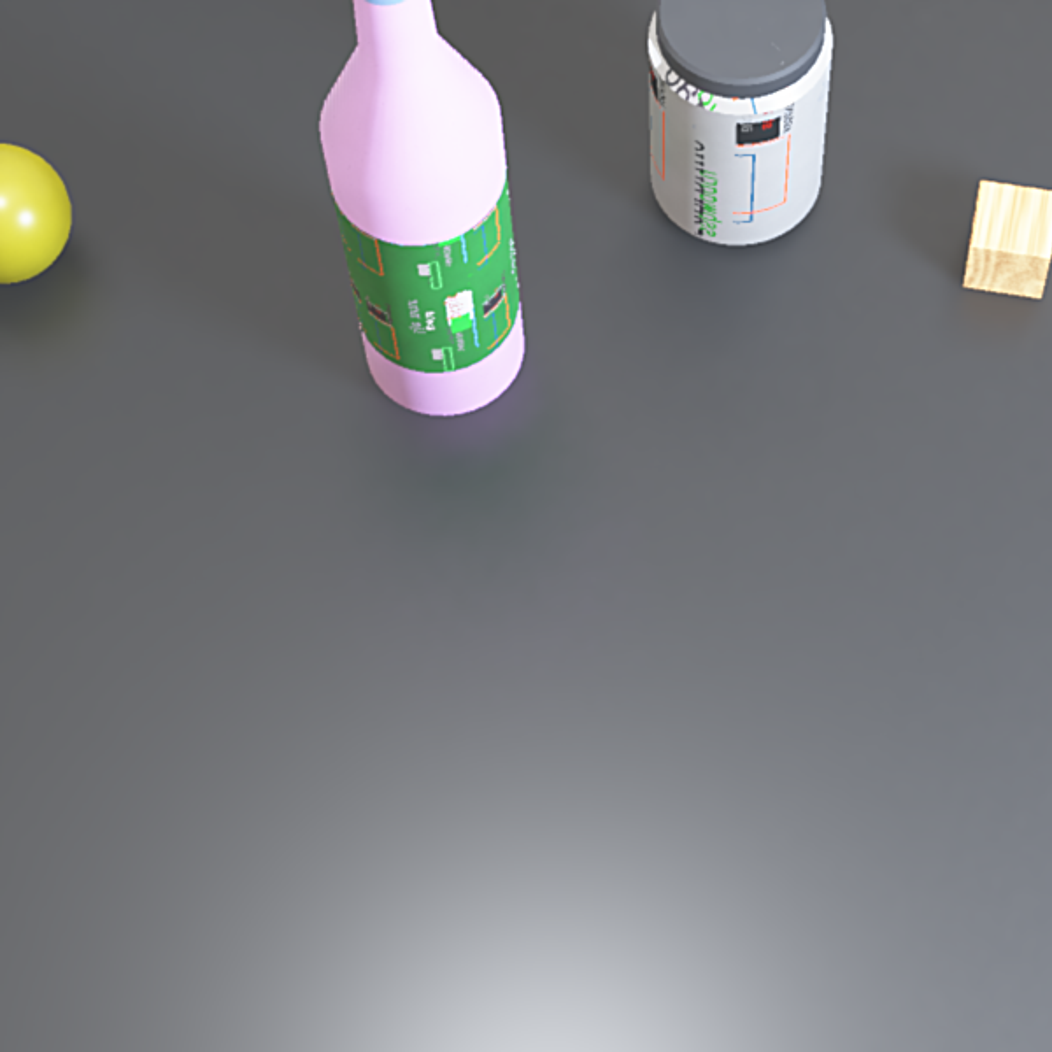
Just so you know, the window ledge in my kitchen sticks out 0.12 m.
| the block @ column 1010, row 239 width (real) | 0.04 m |
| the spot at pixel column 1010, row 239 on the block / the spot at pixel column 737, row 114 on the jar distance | 0.15 m |
